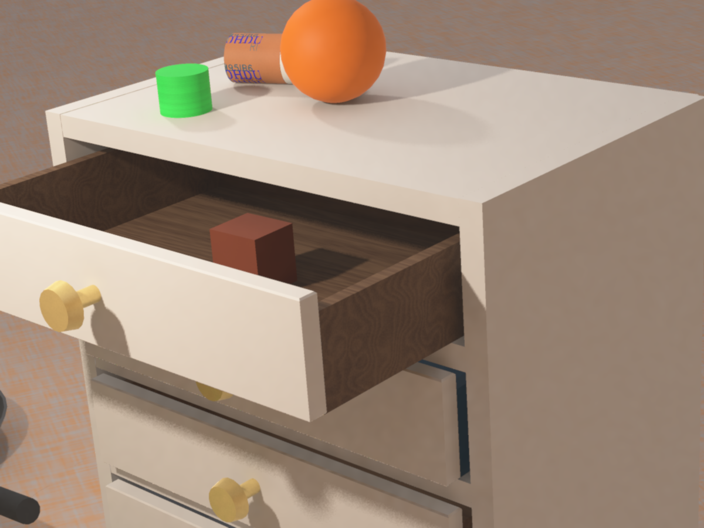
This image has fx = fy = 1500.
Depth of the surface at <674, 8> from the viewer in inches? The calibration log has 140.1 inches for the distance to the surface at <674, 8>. 140.1
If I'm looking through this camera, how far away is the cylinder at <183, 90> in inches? 42.2
